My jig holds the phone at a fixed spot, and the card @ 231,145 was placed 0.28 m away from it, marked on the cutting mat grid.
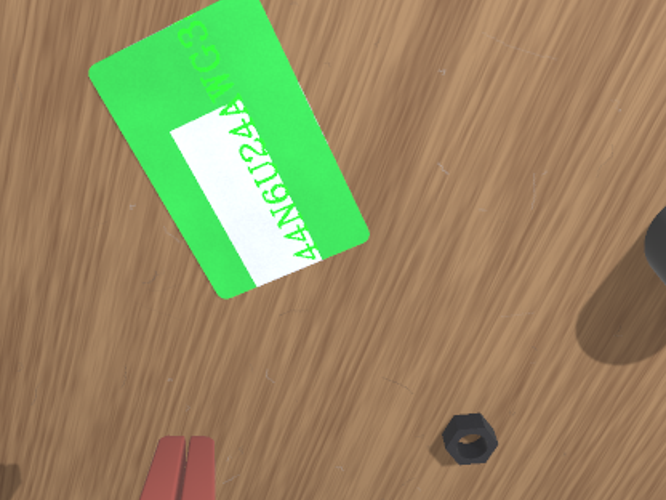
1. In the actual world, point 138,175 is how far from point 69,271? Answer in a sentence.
The segment joining point 138,175 and point 69,271 has a length of 0.047 m.
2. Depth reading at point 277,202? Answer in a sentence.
The z-distance from the camera to point 277,202 is 0.29 m.
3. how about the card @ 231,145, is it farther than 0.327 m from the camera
Nope.
